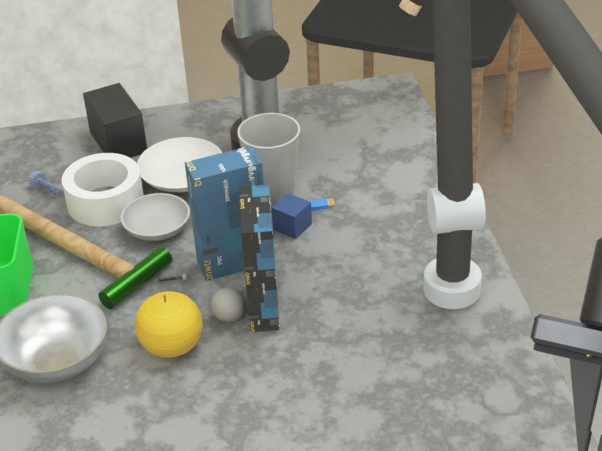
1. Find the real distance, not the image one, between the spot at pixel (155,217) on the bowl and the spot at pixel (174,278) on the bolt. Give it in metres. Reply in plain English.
About 0.14 m, straight-line.
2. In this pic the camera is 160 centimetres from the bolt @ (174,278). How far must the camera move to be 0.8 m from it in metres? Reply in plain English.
Going by the figure you gave, it's 0.8 m.
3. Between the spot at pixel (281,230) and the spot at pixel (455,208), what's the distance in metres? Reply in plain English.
Straight line: 0.3 m.
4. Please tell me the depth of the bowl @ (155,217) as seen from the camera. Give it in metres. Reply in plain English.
The camera is 1.71 m from the bowl @ (155,217).
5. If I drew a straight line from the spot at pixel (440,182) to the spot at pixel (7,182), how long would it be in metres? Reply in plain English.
0.69 m
